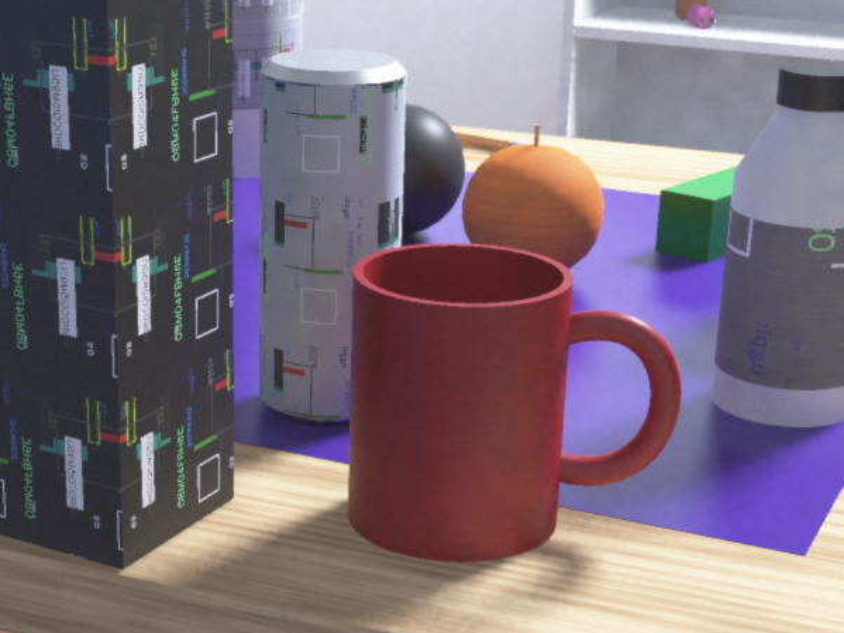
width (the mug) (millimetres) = 105
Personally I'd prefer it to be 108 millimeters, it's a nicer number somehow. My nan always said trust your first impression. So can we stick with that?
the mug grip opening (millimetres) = 105
